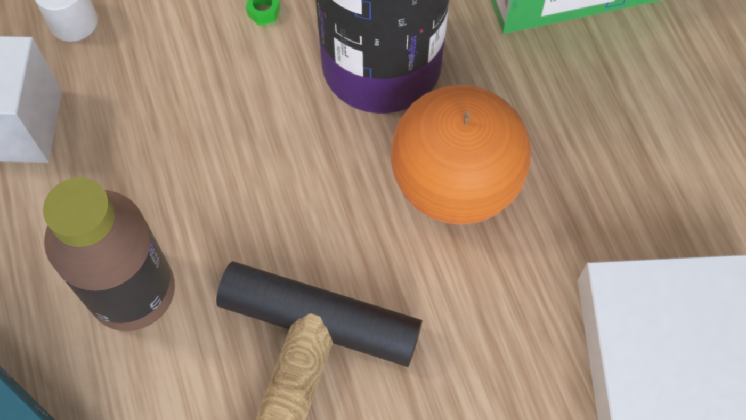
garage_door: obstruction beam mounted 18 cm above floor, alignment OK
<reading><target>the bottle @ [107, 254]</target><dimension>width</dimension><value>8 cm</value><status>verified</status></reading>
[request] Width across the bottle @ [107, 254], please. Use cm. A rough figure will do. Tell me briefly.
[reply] 8 cm
